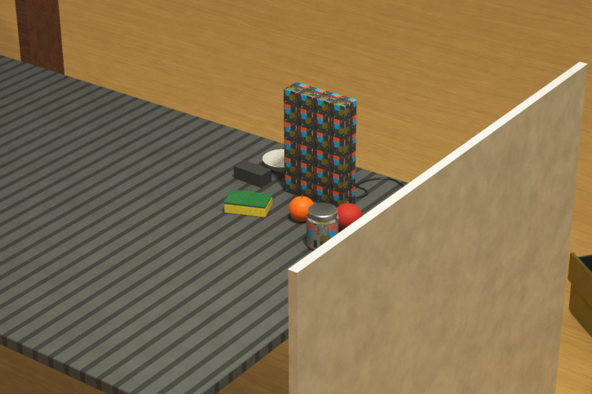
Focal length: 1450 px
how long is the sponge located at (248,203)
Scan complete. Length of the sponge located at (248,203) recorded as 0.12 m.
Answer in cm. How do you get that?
Actual span ≈ 12.0 cm (as stated)
No estimate is needed, so the answer is 12.0 cm.
